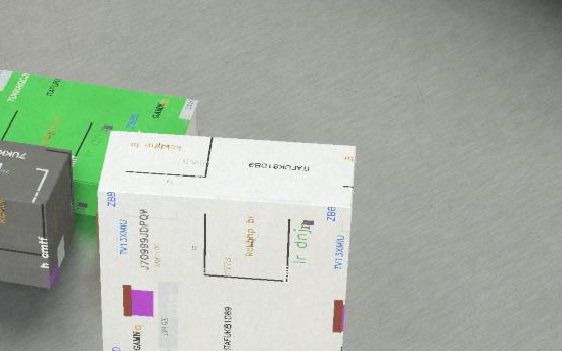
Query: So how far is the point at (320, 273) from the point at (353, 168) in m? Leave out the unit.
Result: 0.07
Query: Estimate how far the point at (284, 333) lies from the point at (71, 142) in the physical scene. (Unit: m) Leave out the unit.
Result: 0.34
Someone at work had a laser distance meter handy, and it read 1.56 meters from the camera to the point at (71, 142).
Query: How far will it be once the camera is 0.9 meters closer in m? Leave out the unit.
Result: 0.66
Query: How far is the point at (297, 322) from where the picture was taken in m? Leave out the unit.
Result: 1.28
